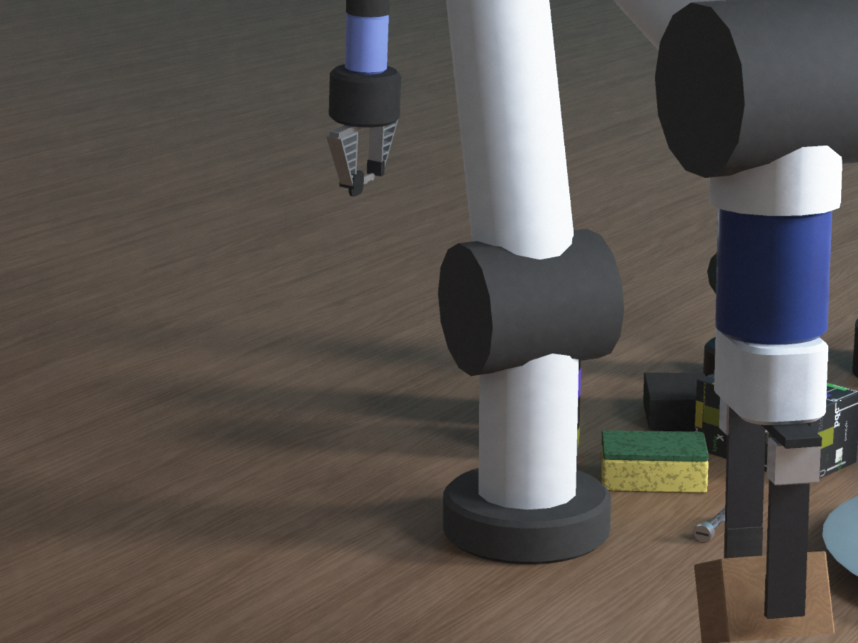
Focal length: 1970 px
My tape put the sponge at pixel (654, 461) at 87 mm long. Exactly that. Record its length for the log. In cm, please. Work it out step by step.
Physical span = 8.7 cm, as given
There's nothing to calculate: the length is 8.7 cm.
